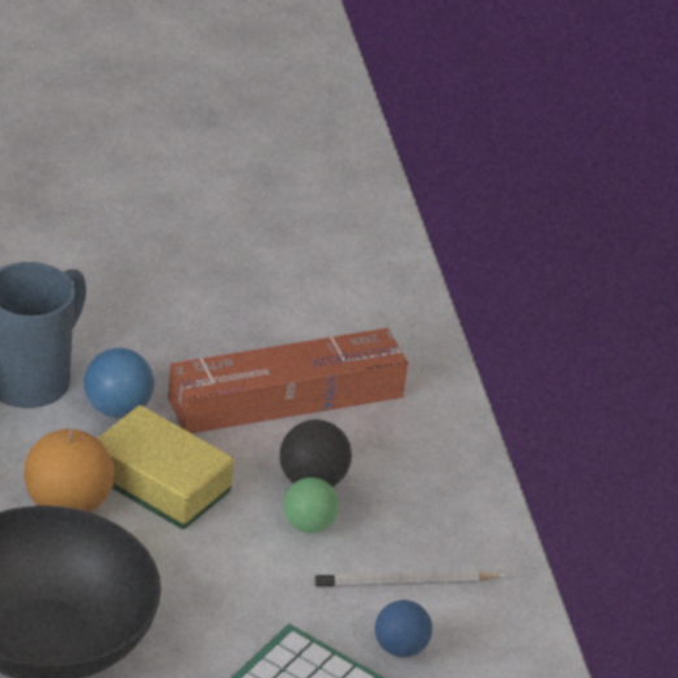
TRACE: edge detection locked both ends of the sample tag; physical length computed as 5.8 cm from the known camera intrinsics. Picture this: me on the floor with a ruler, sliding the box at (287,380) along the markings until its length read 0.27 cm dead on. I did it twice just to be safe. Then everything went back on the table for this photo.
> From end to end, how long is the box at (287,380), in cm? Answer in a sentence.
Roughly 20 cm. The 0.27 cm figure must have the wrong number or unit.
